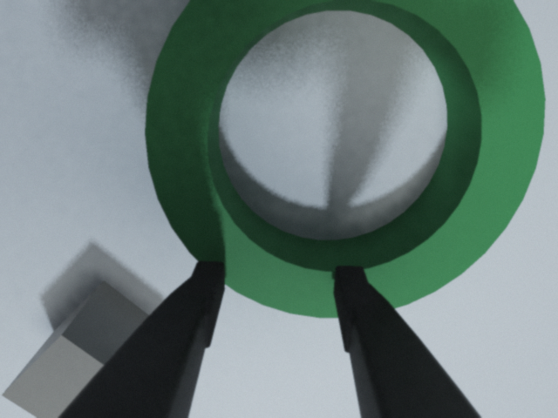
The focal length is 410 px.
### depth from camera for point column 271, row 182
14.1 cm or so.

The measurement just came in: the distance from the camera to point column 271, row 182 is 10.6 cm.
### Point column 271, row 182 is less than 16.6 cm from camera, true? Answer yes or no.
yes

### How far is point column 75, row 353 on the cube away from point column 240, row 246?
4.6 cm

